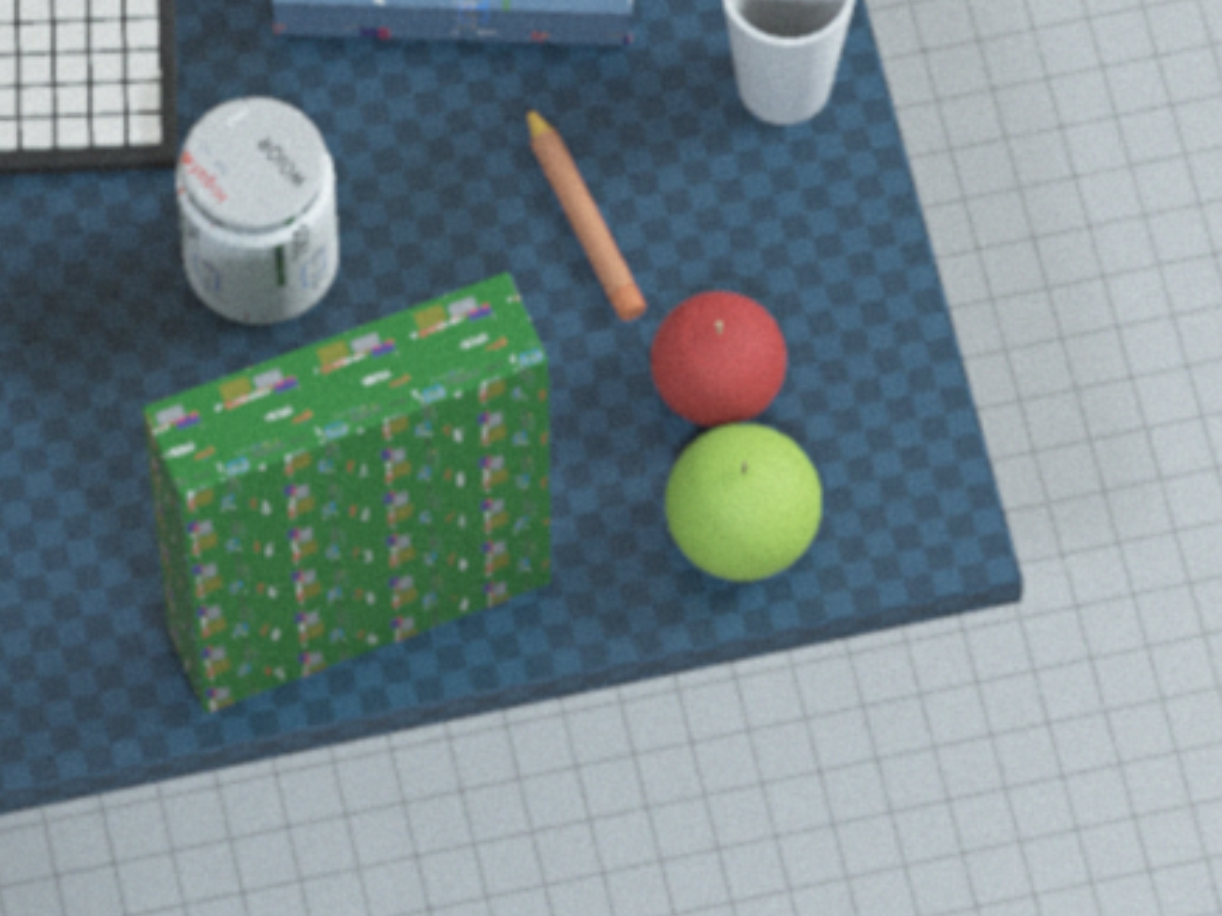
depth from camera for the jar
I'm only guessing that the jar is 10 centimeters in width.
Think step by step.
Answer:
Real size ≈ 7.8 cm
Edge pixels: (182, 215), (333, 205)
Size in the image = √((333 − 182)² + (215 − 205)²) = 151 px
Focal length ≈ 8110 px
Depth = focal length × real size / size in the image = 8110 × 7.8 / 151 = 418.9 cm
